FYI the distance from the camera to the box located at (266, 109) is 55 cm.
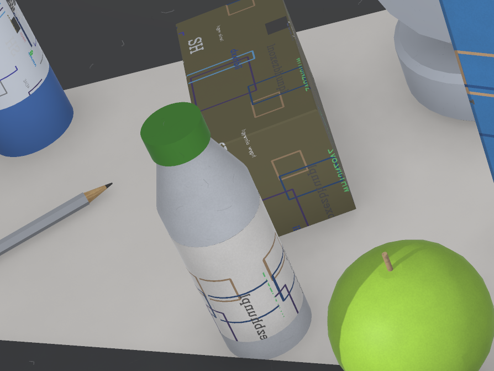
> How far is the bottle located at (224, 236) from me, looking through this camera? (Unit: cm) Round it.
49 cm
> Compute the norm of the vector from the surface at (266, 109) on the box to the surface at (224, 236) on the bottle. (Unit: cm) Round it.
8 cm
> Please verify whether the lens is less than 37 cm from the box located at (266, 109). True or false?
false
